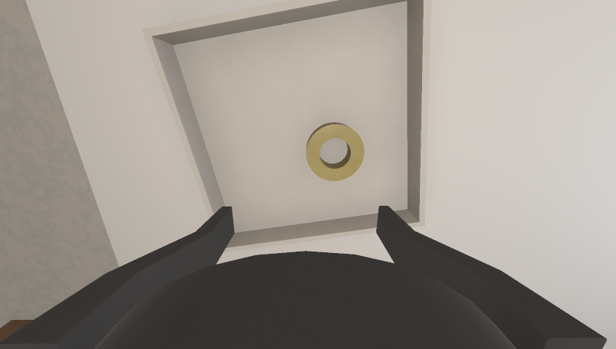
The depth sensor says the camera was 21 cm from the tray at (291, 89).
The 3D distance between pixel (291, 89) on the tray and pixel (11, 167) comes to 174.6 cm.
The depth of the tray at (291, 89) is 21 cm.
